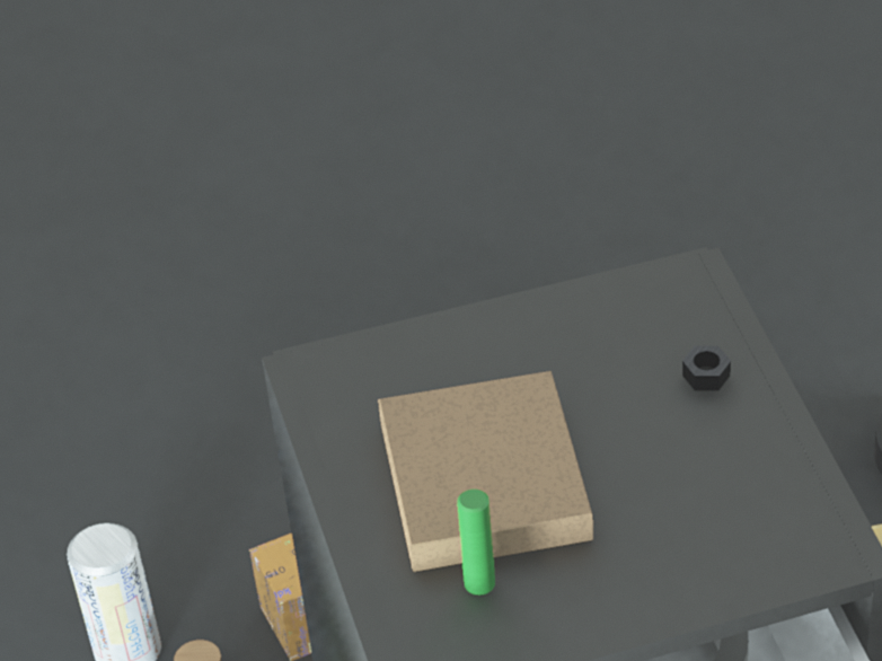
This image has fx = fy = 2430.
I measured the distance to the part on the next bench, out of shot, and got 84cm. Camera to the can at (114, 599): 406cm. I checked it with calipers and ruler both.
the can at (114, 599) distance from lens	406cm
